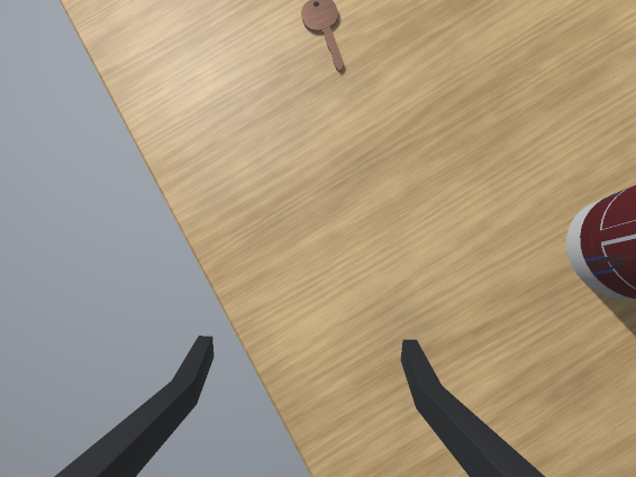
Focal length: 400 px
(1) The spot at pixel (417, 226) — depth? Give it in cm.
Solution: About 25.1 centimeters.
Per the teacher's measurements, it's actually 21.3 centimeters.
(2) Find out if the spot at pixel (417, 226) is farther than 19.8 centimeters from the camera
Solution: Yes.
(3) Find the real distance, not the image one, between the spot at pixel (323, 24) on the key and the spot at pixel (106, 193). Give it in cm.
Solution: About 101.6 centimeters.
